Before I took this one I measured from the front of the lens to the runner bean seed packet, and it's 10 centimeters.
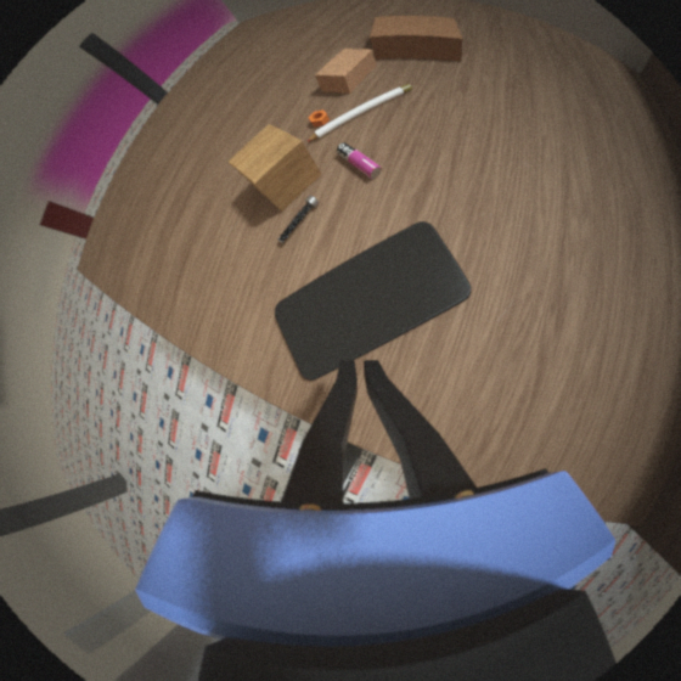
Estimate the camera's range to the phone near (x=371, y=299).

The phone near (x=371, y=299) sits about 19.9 centimeters away.

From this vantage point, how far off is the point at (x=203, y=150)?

Close to 27.6 centimeters.

